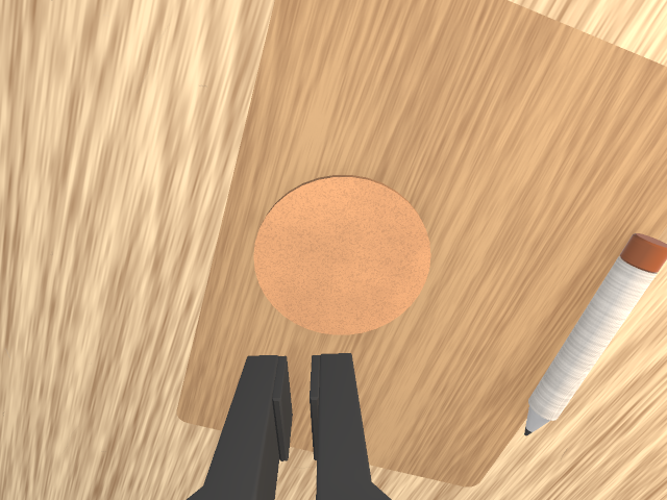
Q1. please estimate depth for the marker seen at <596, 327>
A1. Roughly 9 inches.

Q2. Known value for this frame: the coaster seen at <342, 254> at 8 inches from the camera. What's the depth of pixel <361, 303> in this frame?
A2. Roughly 8 inches.

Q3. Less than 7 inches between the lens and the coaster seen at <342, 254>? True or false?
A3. False.

